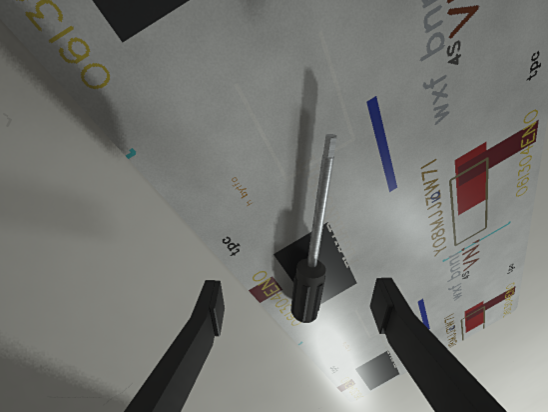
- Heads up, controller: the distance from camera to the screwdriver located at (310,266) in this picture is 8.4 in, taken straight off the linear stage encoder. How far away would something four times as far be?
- 33.6 in.
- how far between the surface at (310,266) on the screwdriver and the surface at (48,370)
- 8.4 in.
